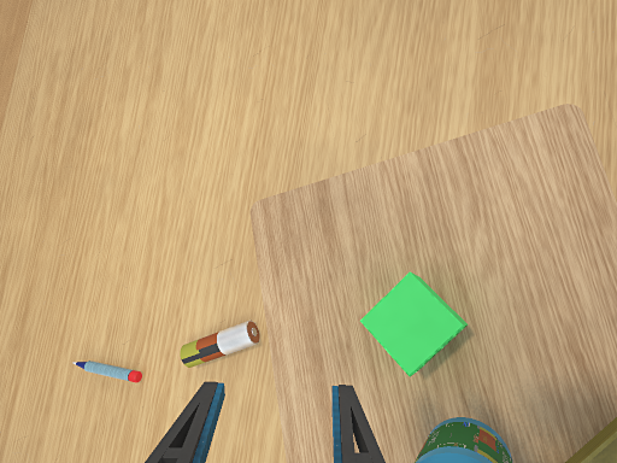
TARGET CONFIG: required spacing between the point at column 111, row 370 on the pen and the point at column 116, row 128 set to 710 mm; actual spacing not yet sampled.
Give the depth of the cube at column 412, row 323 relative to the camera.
about 289 mm

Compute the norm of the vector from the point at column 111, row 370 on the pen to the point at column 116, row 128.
about 260 mm

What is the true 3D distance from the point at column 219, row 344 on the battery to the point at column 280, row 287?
about 69 mm

